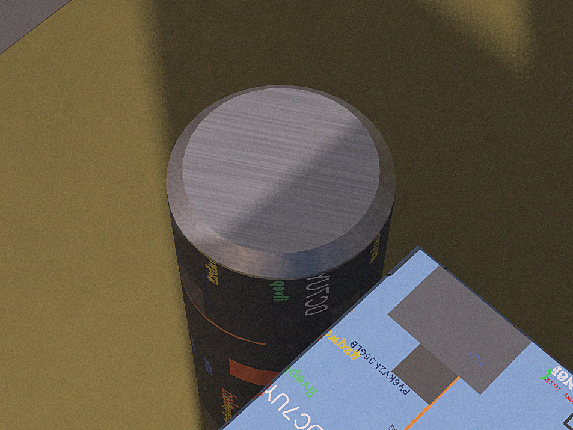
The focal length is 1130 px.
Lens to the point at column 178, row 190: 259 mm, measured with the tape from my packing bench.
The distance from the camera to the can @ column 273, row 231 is 252 mm.
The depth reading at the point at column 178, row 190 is 259 mm.
